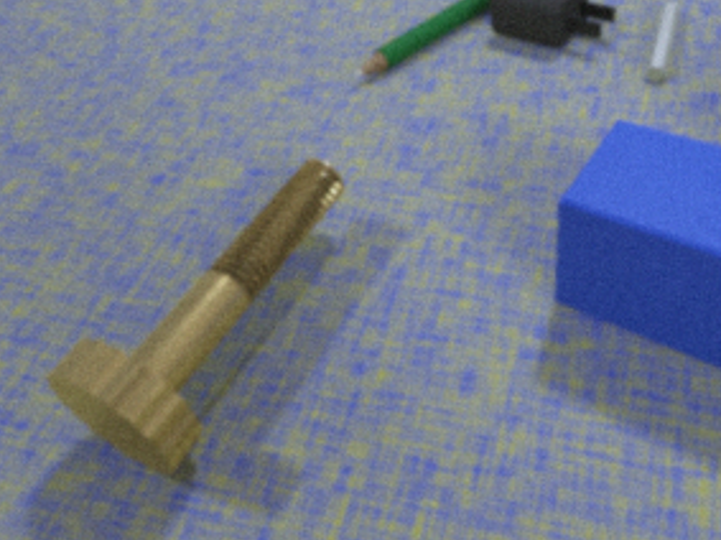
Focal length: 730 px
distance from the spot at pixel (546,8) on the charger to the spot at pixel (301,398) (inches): 7.1
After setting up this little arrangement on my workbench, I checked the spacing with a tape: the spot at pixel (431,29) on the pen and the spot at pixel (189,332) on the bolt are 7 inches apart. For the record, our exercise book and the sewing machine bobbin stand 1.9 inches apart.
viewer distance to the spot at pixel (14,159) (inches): 11.8
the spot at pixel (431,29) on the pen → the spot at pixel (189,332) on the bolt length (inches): 7
